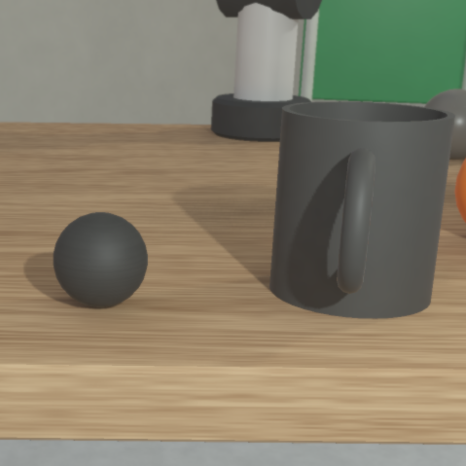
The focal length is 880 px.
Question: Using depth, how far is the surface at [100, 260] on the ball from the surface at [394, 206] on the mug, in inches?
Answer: 4.7

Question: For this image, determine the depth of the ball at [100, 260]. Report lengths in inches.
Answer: 13.8

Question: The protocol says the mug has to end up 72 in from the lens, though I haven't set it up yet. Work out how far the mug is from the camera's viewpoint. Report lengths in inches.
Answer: 13.8

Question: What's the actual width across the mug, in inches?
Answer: 2.7

